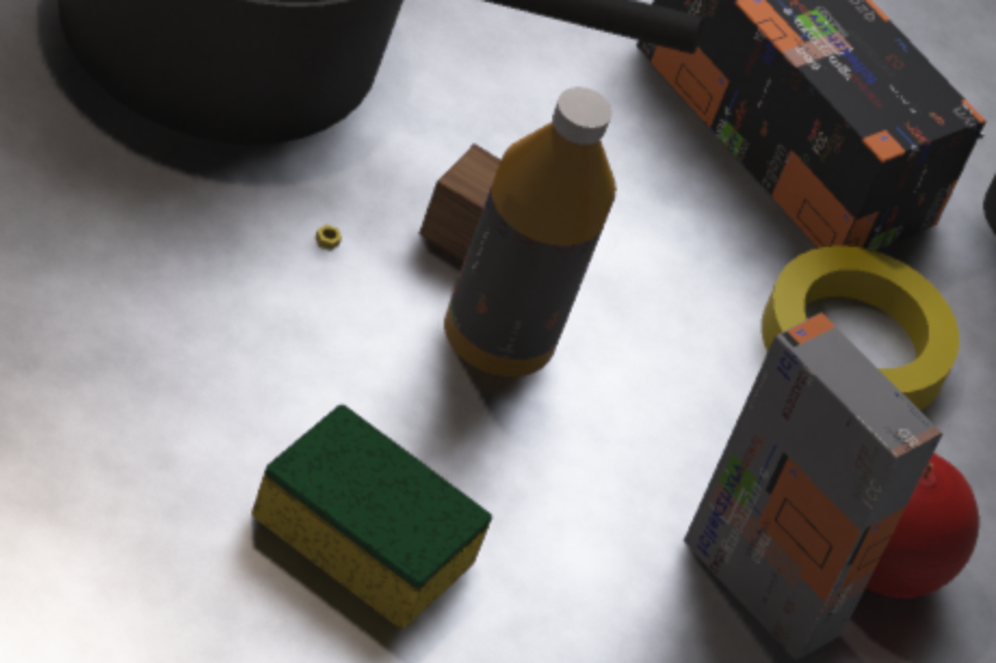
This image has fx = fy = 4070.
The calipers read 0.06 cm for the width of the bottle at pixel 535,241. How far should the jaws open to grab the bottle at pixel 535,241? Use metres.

About 0.06 m, going by the photo. Is 0.06 cm a typo?

